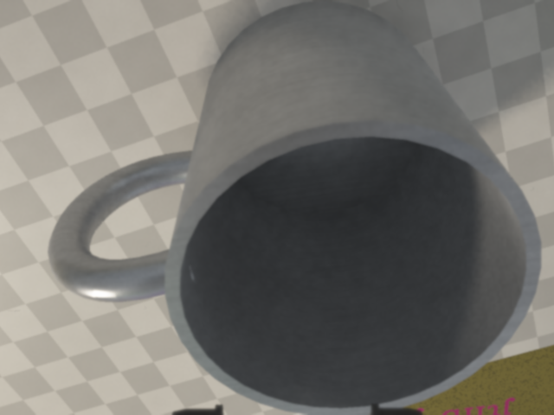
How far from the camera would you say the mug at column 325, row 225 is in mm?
202
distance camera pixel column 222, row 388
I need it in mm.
262
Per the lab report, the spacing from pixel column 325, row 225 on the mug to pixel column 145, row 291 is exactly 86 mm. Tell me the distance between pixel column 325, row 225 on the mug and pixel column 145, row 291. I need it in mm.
86
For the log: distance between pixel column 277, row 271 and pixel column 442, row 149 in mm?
84
